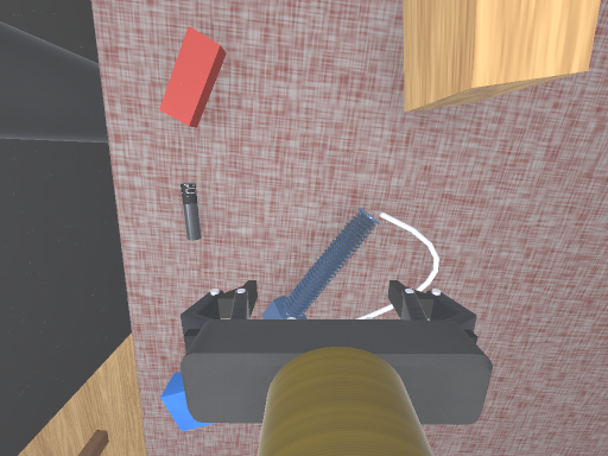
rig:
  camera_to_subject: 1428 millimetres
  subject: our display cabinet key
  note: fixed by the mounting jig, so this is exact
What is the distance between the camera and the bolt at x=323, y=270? 194 millimetres
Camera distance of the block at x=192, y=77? 161 millimetres
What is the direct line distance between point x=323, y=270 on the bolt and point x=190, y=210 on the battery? 111 millimetres
